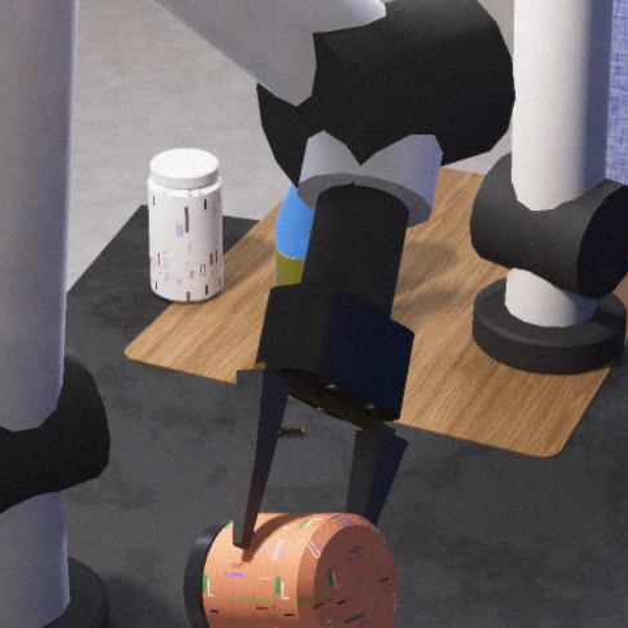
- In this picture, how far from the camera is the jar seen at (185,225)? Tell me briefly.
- It's about 1.82 m away.
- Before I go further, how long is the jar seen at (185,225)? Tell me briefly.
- That's around 0.15 m.
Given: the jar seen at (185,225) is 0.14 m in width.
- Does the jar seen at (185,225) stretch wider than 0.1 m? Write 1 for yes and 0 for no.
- 1
